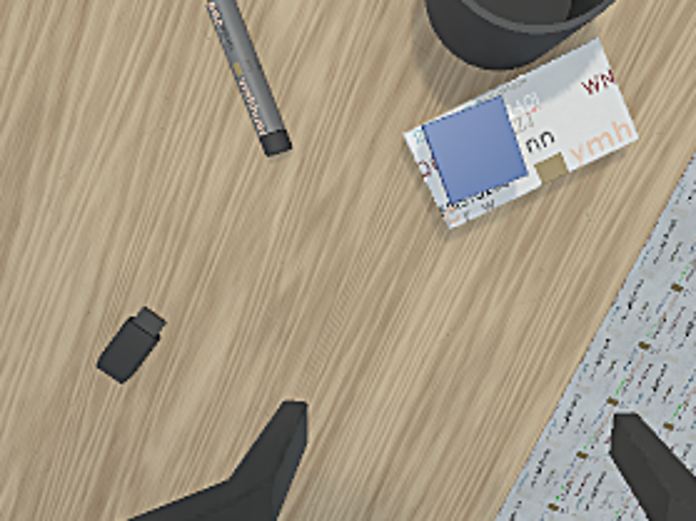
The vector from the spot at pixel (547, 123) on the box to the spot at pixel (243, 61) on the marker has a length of 0.178 m.
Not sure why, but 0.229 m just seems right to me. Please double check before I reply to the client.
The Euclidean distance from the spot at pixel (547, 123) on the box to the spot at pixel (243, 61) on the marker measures 0.178 m.
